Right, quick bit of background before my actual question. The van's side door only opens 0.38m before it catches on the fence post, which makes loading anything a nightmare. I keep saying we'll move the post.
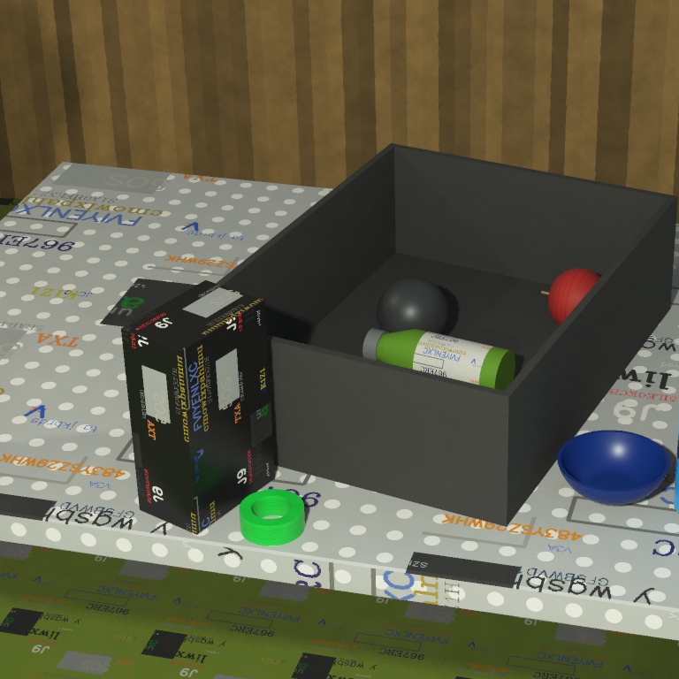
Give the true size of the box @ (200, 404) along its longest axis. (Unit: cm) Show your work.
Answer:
Depth ≈ 141.4 cm
Edges: (191, 288), (205, 528)
Size in pixels = √((205 − 191)² + (528 − 288)²) = 240 px
Focal length ≈ 1800 px
Real size = depth × size in pixels ÷ focal length = 141.4 × 240 ÷ 1800 = 18.9 cm
